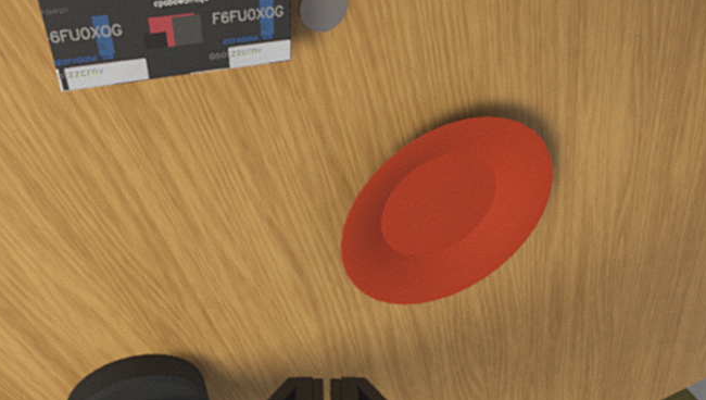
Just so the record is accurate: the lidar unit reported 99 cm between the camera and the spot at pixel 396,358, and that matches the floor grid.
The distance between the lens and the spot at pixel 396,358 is 99 cm.
